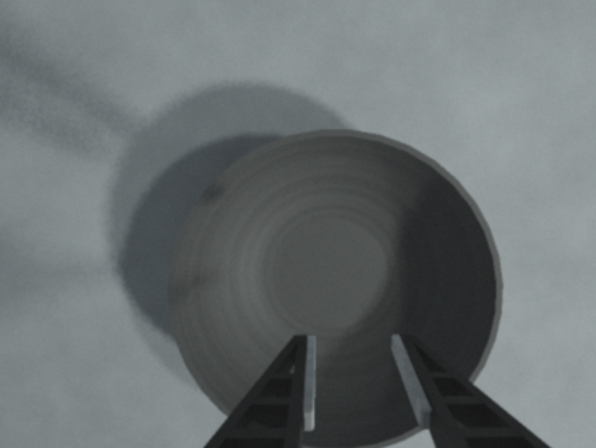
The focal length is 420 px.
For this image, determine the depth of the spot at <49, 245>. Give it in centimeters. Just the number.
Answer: 24.7
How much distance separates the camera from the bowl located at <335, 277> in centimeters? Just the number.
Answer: 23.7
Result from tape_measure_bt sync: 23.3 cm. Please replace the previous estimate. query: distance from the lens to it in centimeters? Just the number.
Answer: 23.3
